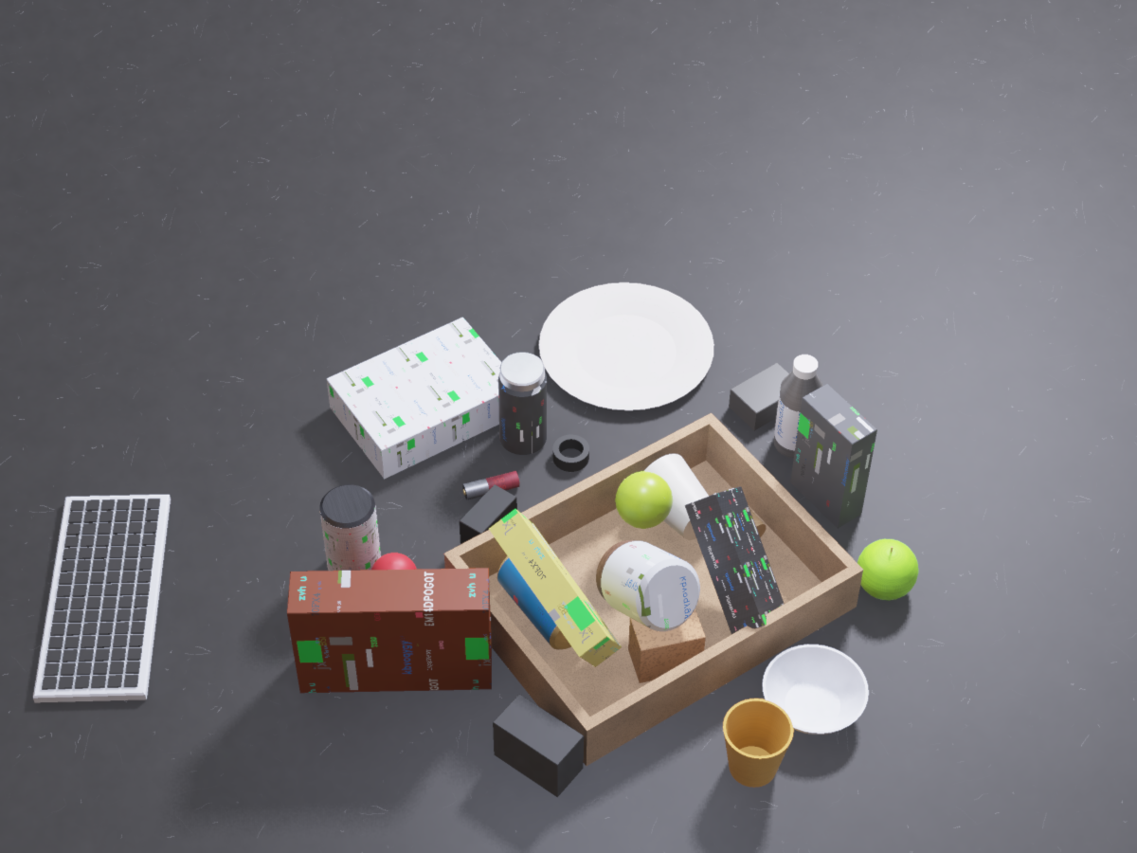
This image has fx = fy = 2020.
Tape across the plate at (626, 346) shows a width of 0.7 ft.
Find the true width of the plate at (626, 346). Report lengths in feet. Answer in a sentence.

The width across the plate at (626, 346) works out to 0.7 ft.

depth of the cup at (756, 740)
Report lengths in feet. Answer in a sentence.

The cup at (756, 740) is at a depth of 7 ft.

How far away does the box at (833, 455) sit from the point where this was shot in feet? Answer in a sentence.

In camera coordinates, the box at (833, 455) has a depth of 7.4 ft.

